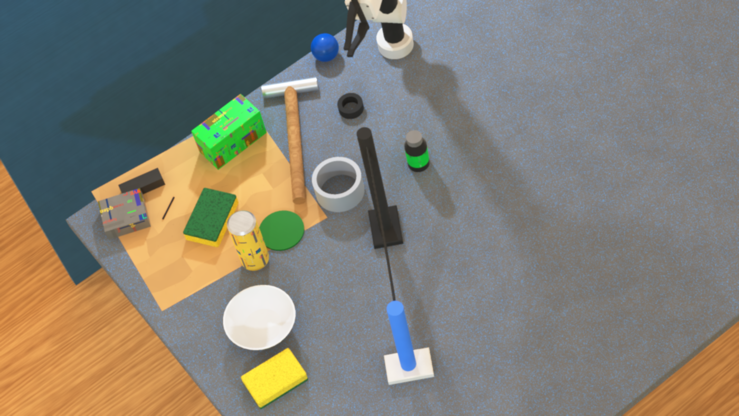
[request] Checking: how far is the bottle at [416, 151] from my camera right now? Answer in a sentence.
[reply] Seen from the camera, the bottle at [416, 151] lies at a depth of 2.8 metres.
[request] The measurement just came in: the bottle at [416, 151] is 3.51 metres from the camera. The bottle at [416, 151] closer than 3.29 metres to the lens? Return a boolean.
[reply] false
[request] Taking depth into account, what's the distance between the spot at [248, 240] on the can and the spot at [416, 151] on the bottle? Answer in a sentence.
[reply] In the real scene, the spot at [248, 240] on the can and the spot at [416, 151] on the bottle are separated by 0.46 metres, point to point.
